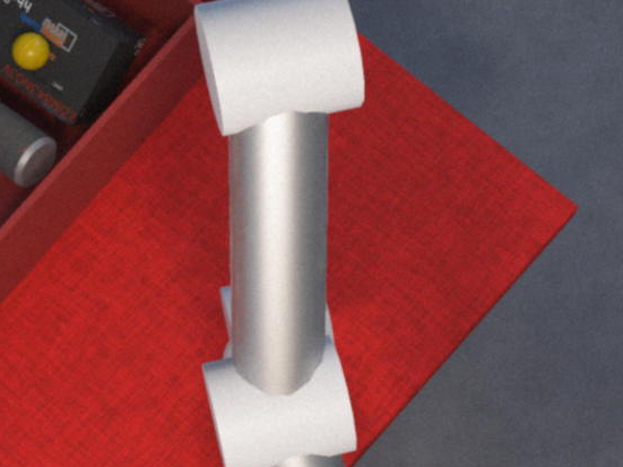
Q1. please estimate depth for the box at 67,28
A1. 1.494 meters.

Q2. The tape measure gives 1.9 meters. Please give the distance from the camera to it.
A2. 1.9 meters.

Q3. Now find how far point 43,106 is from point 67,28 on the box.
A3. 0.1 meters.

